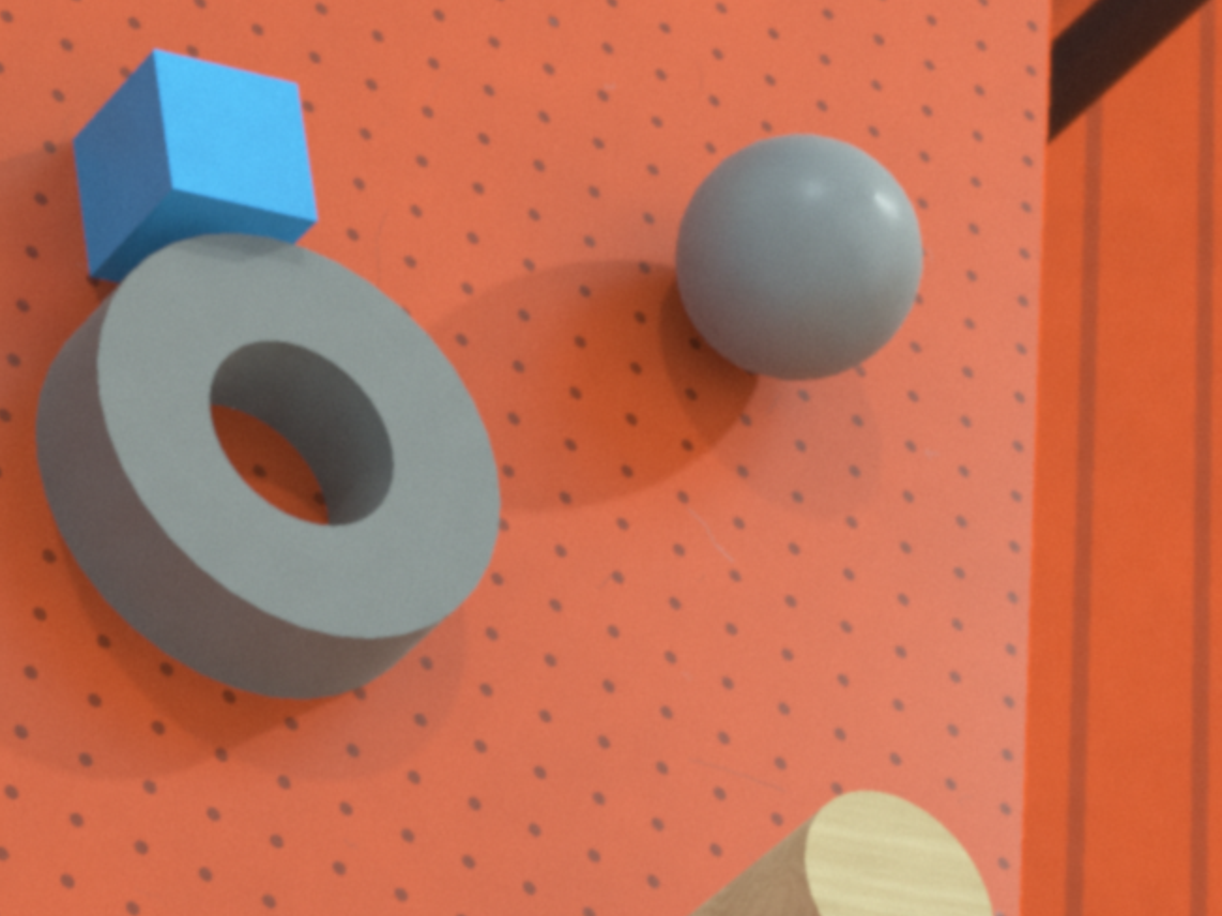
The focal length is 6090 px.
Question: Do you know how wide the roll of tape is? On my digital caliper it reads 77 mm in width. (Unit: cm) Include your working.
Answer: Physical size = 7.7 cm (from the question)
So the width is 7.7 cm.
